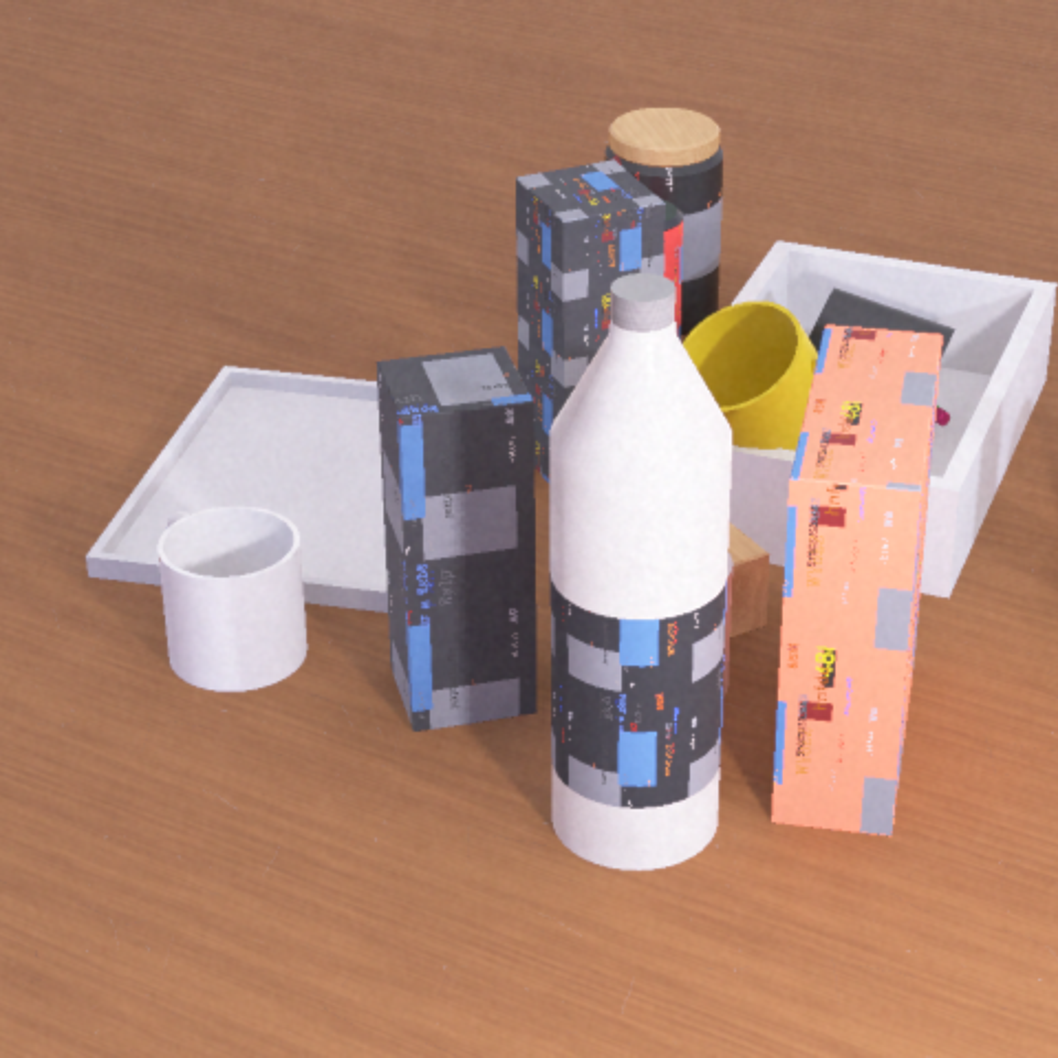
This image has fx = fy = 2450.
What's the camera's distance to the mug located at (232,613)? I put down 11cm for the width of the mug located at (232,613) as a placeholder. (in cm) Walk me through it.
Physical span: about 7.8 cm
Edges: (164, 603), (303, 594)
Span in the image = sqrt((303 - 164)^2 + (603 - 594)^2) = 139 px
Depth = focal length * physical span / span in the image = 2450 * 7.8 / 139 = 137.5 cm
